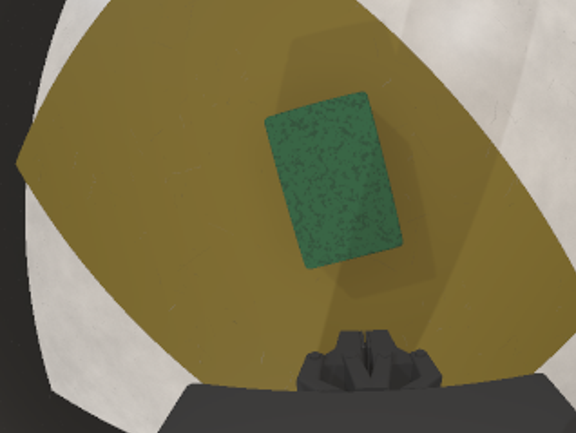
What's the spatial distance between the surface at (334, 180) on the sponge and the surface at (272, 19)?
About 141mm.
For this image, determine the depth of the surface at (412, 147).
About 221mm.
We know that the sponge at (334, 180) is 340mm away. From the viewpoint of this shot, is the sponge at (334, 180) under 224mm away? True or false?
False.
